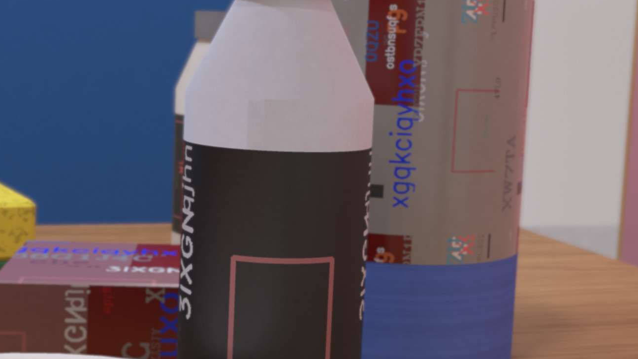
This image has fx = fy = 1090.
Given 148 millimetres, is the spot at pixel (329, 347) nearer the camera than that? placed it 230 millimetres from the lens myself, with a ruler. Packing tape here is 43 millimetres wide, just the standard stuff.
No
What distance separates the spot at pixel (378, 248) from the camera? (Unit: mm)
276 millimetres
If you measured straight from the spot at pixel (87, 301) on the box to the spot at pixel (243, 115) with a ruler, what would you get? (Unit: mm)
85 millimetres
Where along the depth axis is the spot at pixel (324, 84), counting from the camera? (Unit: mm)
223 millimetres
